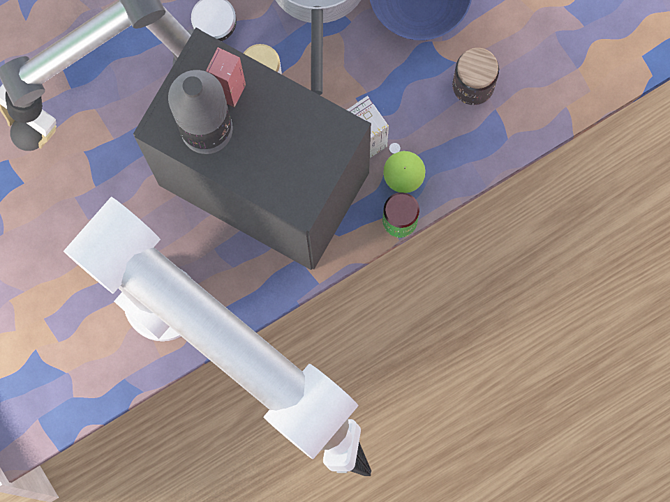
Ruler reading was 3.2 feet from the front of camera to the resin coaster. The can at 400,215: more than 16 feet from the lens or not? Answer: nope
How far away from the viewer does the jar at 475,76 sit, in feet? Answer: ~12.4 feet
